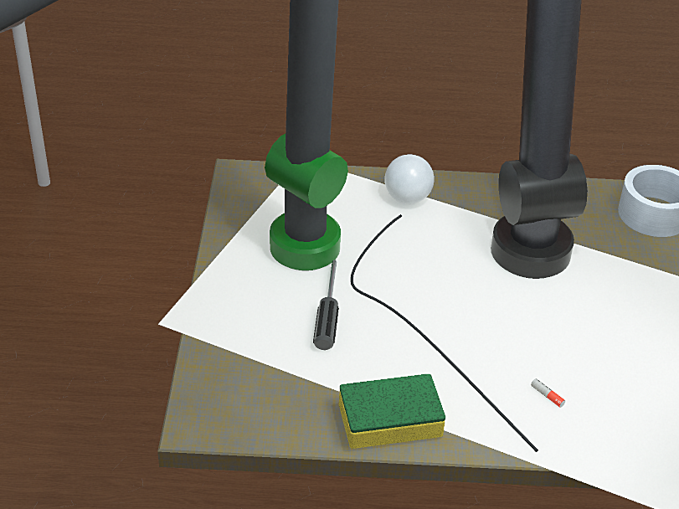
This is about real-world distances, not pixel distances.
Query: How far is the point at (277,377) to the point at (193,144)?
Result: 5.6ft
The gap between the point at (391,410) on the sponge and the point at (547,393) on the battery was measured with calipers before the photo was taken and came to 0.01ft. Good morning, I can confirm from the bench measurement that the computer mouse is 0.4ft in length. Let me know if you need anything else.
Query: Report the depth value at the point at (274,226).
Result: 5ft
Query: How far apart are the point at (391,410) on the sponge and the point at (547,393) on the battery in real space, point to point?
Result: About 0.6ft, going by the photo. Is 0.01ft a typo?
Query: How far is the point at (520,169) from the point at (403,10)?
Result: 7.2ft
